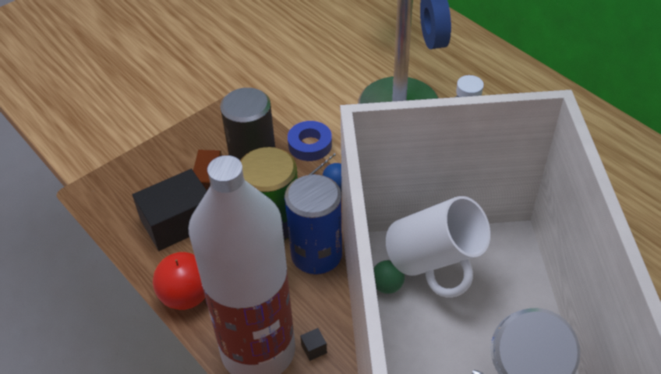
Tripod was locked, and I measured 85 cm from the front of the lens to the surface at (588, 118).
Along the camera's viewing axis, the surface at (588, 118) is 85 cm out.
